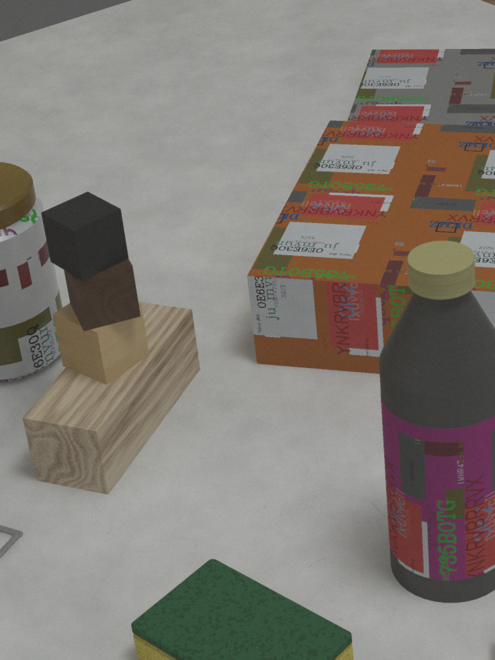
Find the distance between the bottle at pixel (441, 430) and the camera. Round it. 0.69 metres
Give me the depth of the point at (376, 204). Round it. 0.96 metres
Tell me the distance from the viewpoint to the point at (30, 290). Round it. 0.92 metres
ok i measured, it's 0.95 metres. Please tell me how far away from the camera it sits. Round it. 0.95 metres
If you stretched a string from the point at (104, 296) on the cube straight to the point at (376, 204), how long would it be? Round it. 0.22 metres
